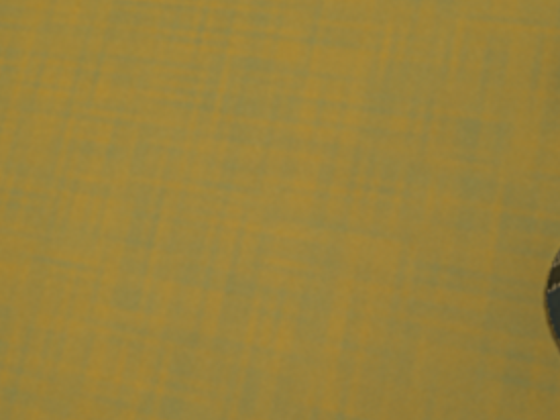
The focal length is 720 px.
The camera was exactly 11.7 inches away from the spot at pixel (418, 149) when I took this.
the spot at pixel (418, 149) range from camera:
11.7 inches.
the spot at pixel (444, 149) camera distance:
11.7 inches.
